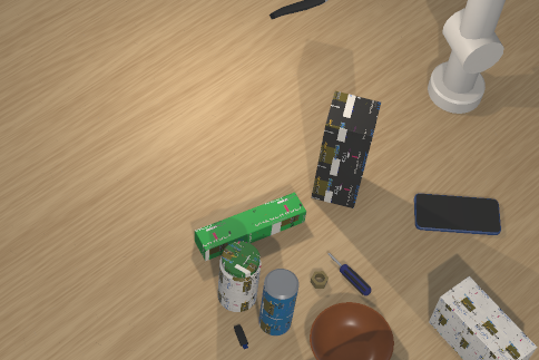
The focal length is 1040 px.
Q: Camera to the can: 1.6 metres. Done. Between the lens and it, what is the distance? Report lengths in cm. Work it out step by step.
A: Distance from the camera = 160.0 cm (as stated)
There's nothing to calculate: the depth is 160.0 cm.
